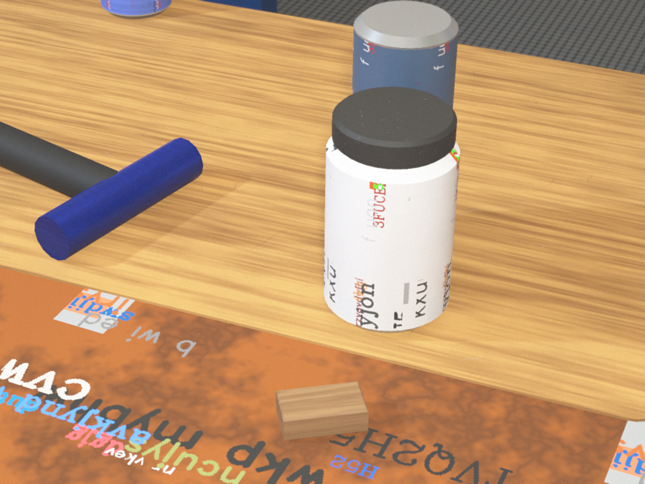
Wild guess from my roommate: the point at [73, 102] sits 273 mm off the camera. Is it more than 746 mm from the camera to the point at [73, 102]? Yes.
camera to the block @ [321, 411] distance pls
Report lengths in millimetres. Around 616 mm.
